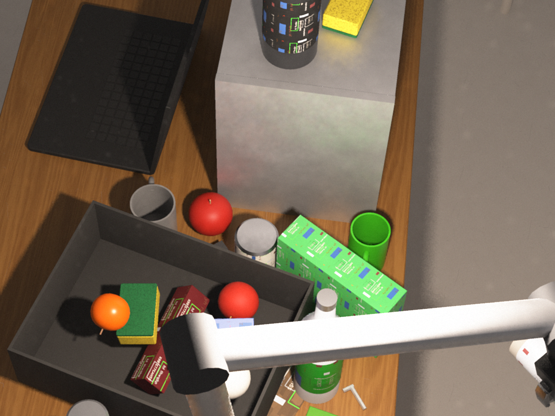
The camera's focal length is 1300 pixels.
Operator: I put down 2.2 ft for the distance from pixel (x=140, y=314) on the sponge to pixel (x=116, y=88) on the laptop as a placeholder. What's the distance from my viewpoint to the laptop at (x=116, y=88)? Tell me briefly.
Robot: The scene depth at the laptop at (x=116, y=88) is 8 ft.
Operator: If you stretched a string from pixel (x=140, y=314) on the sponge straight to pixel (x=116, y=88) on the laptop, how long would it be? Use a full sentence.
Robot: The straight-line distance between pixel (x=140, y=314) on the sponge and pixel (x=116, y=88) on the laptop is 1.7 ft.
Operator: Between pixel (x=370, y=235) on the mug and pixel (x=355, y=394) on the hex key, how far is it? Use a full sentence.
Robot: Taking depth into account, pixel (x=355, y=394) on the hex key and pixel (x=370, y=235) on the mug are 1 ft apart.
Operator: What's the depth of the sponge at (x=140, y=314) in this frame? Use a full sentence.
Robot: Seen from the camera, the sponge at (x=140, y=314) lies at a depth of 6.9 ft.
